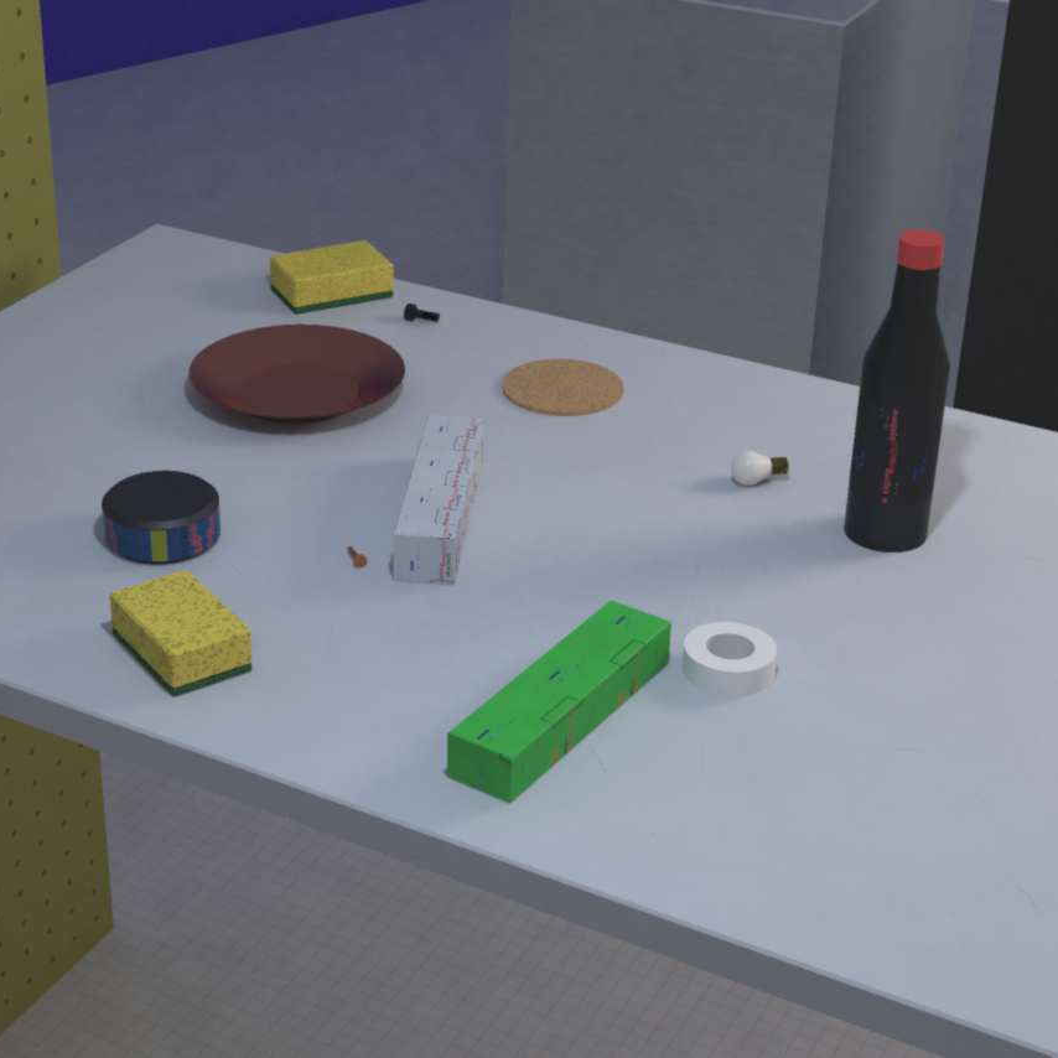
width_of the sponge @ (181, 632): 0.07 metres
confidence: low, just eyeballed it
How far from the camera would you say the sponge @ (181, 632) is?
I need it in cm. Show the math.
Actual size ≈ 6.7 cm
Opposite edges: (145, 668), (215, 597)
Size in the image = √((215 - 145)² + (668 - 597)²) = 100 px
Focal length ≈ 2230 px
Depth = focal length · actual size / size in the image = 2230 · 6.7 / 100 = 149.4 cm
